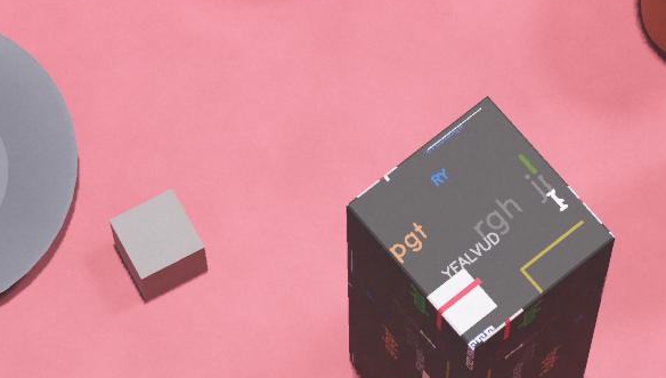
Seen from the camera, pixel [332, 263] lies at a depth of 134 cm.
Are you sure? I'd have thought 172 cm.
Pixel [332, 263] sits 134 cm from the camera.
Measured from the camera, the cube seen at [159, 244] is 132 cm away.
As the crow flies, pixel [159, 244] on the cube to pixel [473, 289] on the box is 22 cm.
